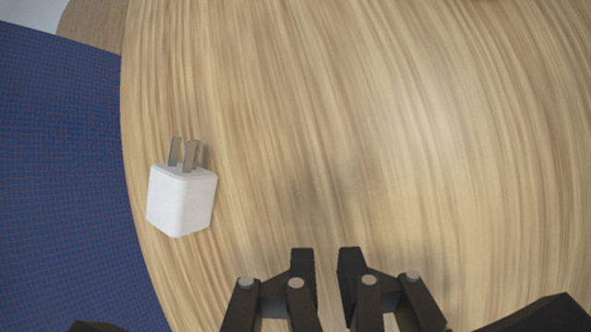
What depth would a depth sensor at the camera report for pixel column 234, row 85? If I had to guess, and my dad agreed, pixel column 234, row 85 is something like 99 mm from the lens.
134 mm
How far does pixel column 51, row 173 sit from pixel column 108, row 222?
159 mm
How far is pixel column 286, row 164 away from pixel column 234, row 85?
59 mm
